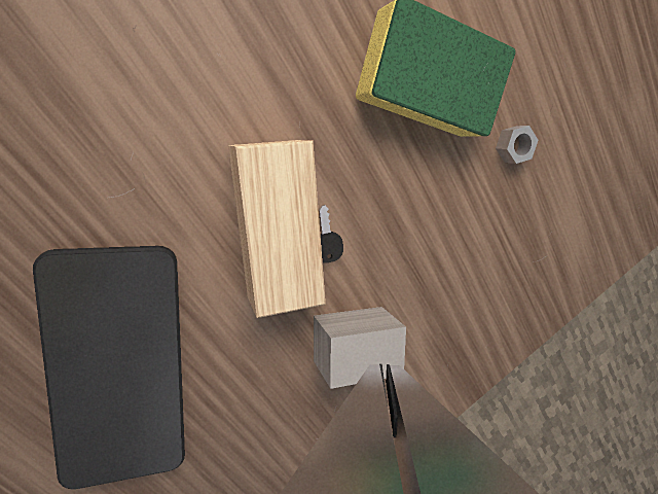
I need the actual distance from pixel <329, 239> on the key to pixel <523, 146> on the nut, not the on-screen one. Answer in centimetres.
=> About 17 cm, straight-line.
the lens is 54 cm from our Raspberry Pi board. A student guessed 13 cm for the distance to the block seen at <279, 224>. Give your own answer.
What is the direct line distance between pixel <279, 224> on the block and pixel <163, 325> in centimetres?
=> Around 10 cm.
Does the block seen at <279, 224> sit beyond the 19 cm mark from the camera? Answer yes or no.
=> yes
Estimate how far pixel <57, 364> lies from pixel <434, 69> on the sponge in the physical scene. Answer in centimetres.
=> 29 cm
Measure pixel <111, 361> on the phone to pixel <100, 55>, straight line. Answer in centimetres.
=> Roughly 18 cm in a straight line.
